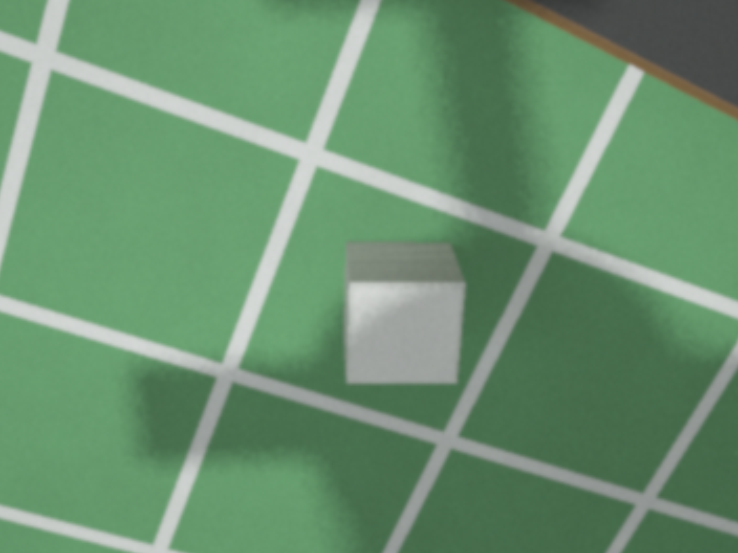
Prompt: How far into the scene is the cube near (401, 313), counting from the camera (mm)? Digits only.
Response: 161

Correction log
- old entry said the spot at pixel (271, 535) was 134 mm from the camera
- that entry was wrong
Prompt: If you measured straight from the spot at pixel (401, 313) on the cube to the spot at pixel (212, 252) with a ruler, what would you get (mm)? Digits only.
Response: 42

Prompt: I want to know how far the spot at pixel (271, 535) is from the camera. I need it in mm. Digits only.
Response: 206

